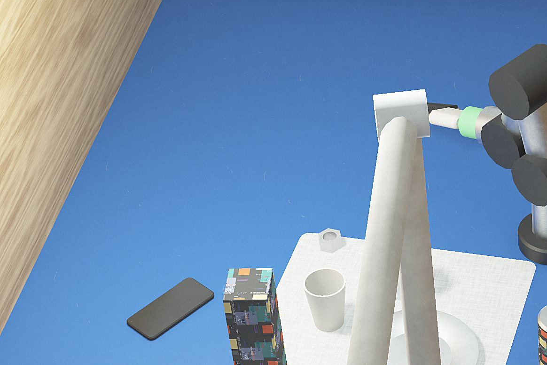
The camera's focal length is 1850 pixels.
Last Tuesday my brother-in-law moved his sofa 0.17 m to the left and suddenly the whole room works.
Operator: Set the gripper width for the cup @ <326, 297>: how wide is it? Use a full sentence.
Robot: The physical width of the cup @ <326, 297> comes out to 0.06 m.
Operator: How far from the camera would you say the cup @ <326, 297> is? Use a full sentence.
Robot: The cup @ <326, 297> sits 3.01 m from the camera.
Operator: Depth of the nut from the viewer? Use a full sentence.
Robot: Measured from the camera, the nut is 3.21 m away.
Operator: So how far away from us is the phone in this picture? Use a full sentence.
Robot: Measured from the camera, the phone is 3.14 m away.
